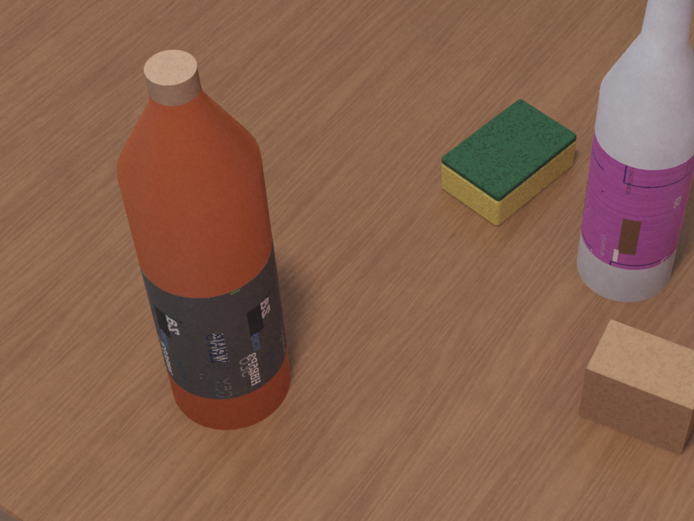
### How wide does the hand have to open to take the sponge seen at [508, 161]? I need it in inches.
2.9

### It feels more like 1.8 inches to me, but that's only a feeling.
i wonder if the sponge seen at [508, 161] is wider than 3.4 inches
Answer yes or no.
no

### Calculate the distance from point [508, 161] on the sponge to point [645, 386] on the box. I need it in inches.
10

